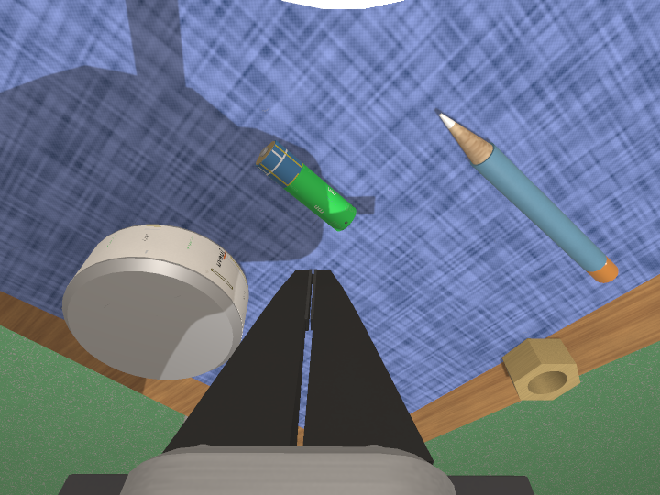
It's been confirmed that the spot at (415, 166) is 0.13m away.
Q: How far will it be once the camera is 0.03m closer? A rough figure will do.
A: That comes to 0.1m.
